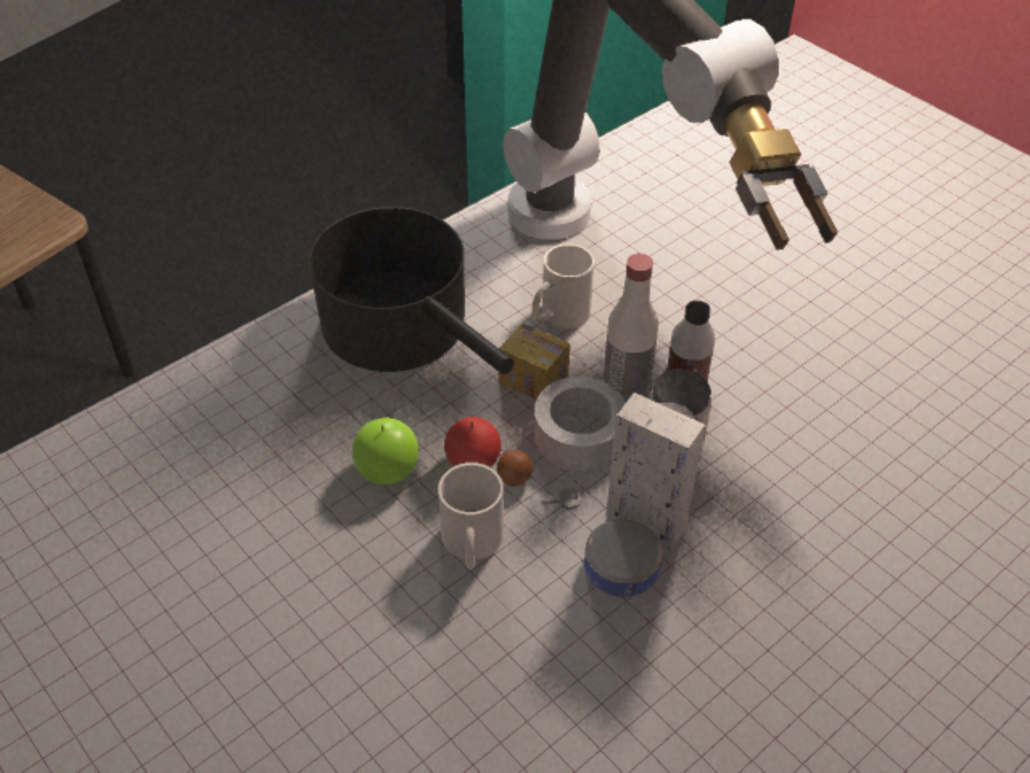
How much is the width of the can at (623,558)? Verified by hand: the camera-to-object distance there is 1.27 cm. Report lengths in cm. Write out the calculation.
1.27 cm can't be right, so I'll go by the picture.
Distance from the camera ≈ 127.2 cm
Edge pixels: (585, 558), (660, 558)
Span in the image = 660 − 585 = 75 px
Focal length ≈ 1160 px
Physical span = distance from the camera × span in the image ÷ focal length = 127.2 × 75 ÷ 1160 = 8.2 cm
